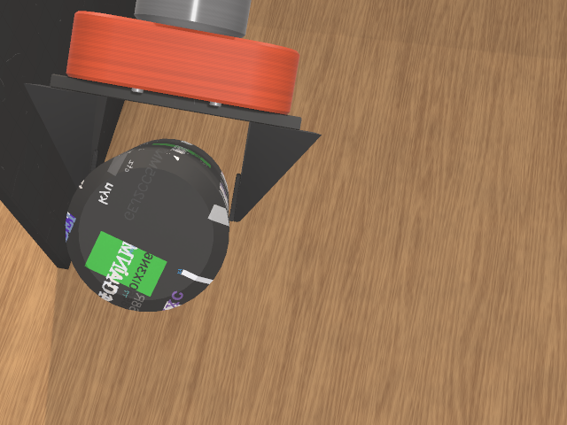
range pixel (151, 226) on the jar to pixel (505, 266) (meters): 1.173
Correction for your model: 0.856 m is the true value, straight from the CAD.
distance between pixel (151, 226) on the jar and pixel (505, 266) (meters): 0.856
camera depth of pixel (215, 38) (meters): 0.277
